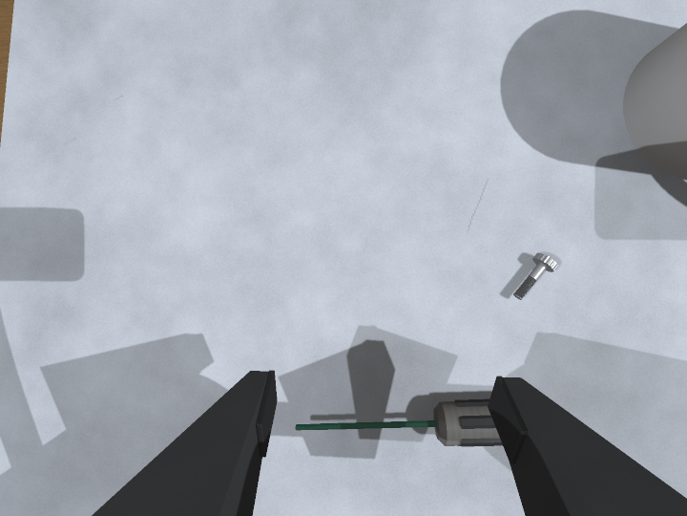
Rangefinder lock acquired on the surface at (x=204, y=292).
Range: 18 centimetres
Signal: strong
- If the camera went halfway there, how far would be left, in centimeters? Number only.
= 9
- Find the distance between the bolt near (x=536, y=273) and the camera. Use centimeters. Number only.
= 16.6
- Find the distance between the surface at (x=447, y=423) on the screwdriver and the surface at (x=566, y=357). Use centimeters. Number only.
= 6.5
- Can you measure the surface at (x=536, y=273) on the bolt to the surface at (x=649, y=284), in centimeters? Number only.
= 5.4
